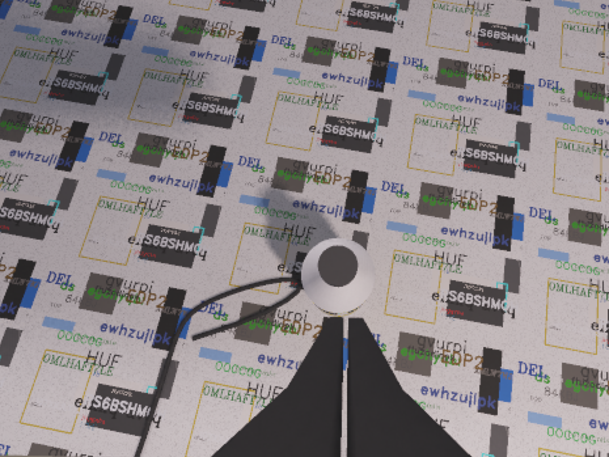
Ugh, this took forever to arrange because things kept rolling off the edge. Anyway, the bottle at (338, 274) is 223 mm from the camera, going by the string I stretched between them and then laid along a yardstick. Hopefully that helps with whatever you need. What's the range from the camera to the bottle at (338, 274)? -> 223 mm
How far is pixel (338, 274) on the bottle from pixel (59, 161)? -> 297 mm
